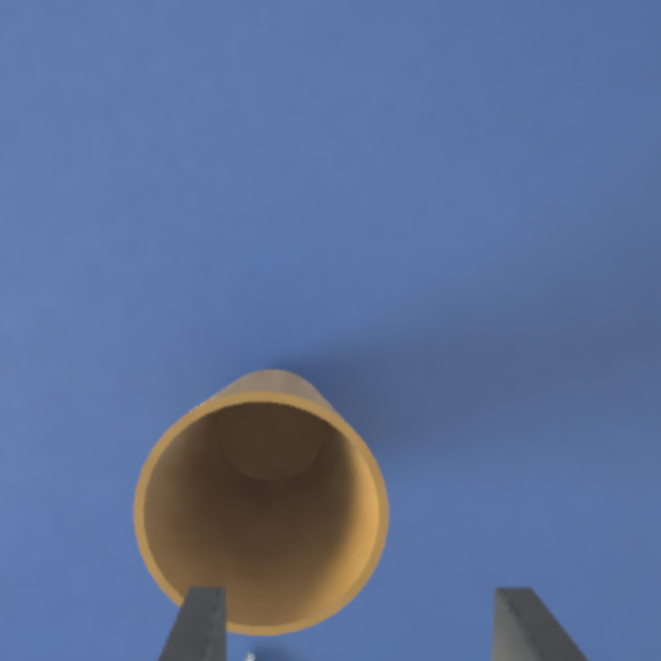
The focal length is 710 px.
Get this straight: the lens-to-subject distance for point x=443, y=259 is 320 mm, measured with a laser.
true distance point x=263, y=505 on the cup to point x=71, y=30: 216 mm.
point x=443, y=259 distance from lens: 320 mm.
